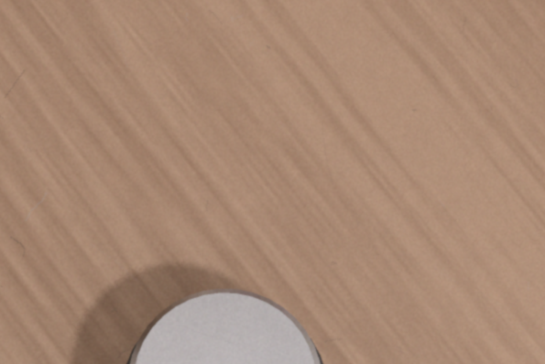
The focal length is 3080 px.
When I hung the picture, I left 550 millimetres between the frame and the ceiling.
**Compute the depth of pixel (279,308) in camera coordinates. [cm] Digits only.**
102.5

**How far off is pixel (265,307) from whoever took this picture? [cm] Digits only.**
102.4

